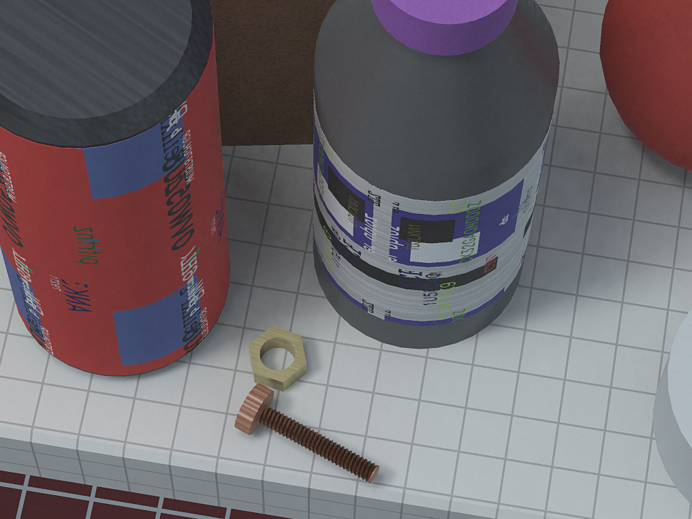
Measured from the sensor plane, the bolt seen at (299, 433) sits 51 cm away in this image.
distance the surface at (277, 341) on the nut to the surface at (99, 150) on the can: 11 cm
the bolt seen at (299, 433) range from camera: 51 cm
